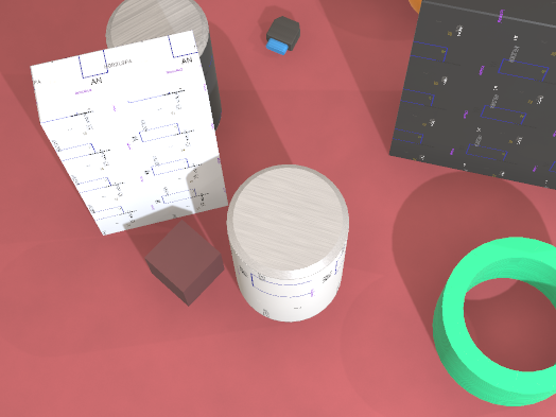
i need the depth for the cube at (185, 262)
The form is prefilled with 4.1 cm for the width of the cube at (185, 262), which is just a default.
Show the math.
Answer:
True span: about 4.6 cm
Edge pixels: (162, 239), (208, 285)
Apparent span = sqrt((208 - 162)^2 + (285 - 239)^2) = 65 px
Focal length: about 970 px
Depth = focal length * true span / apparent span = 970 * 4.6 / 65 = 68.6 cm
